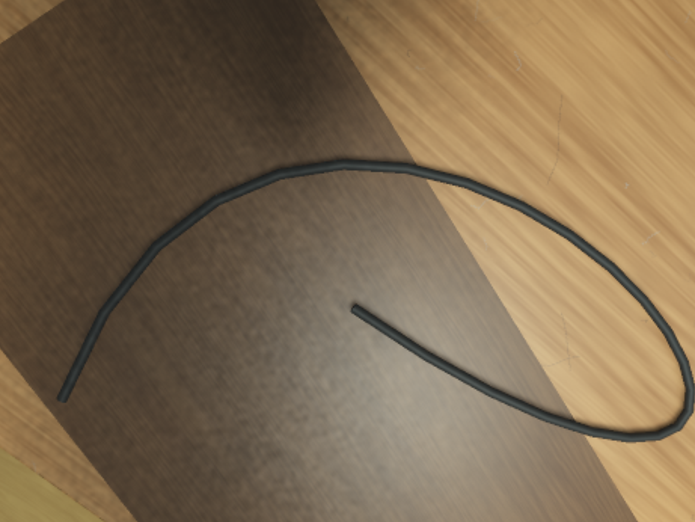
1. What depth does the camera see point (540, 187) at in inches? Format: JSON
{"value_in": 12.3}
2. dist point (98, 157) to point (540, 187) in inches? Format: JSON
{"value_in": 7.7}
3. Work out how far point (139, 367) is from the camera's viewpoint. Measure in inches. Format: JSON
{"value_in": 12.7}
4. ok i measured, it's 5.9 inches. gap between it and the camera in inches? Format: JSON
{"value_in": 5.9}
